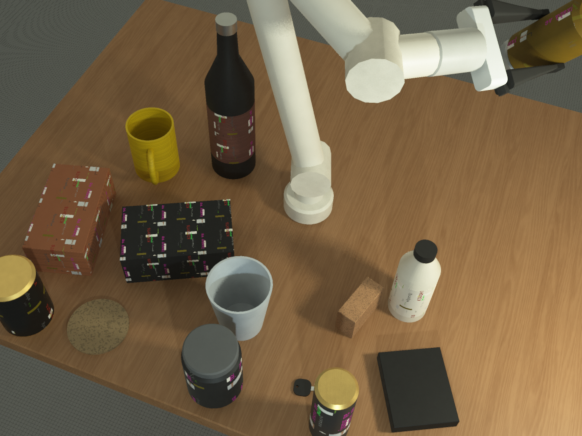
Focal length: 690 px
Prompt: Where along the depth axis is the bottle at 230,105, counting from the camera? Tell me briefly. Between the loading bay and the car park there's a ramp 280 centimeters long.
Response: I'd estimate 102.9 centimeters.

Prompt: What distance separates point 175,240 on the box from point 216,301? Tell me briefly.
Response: Roughly 11.5 centimeters.

